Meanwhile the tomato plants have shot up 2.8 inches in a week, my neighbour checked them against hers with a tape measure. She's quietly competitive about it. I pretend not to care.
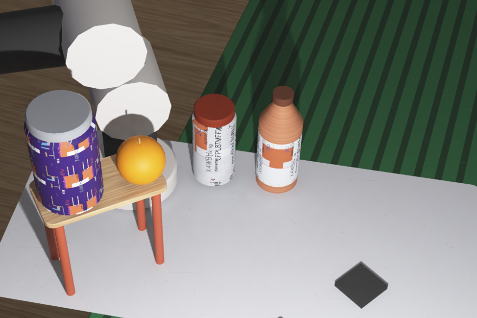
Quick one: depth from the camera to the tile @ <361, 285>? 52.8 inches
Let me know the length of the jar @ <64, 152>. 6.3 inches
